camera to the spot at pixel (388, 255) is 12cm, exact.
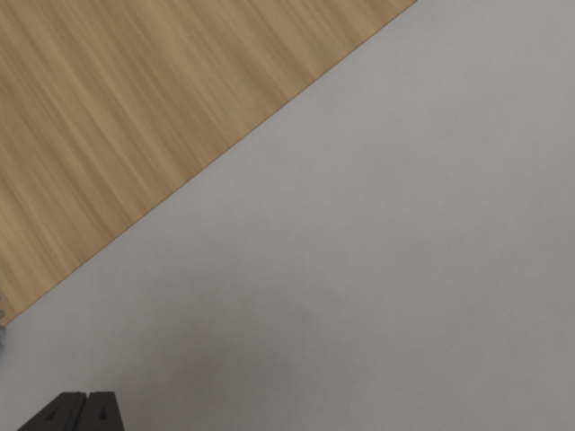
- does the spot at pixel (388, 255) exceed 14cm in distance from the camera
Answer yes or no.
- No
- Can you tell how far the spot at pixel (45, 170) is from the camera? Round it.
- ~14cm
